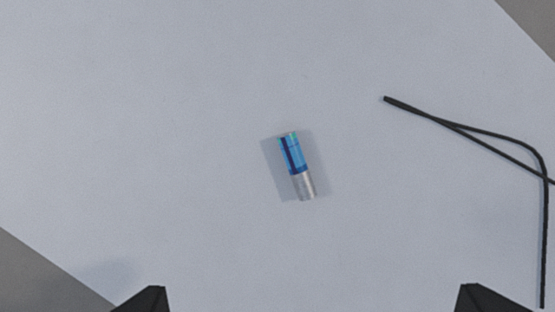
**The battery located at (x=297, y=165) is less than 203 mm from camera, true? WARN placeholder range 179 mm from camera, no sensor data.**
No.

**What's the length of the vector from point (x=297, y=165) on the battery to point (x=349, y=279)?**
108 mm.

